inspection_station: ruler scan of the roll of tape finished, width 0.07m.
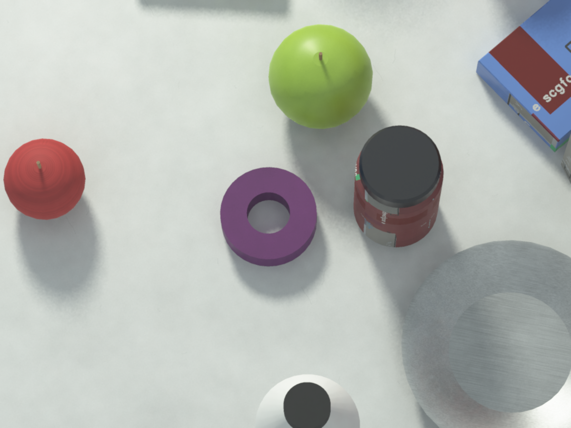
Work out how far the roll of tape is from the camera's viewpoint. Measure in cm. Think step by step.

Actual size = 7.0 cm (given)
Opposite edges: (220, 216), (316, 216)
Size in pixels = 316 - 220 = 96 px
Focal length: about 2160 px
Depth = focal length * actual size / size in pixels = 2160 * 7.0 / 96 = 157.5 cm
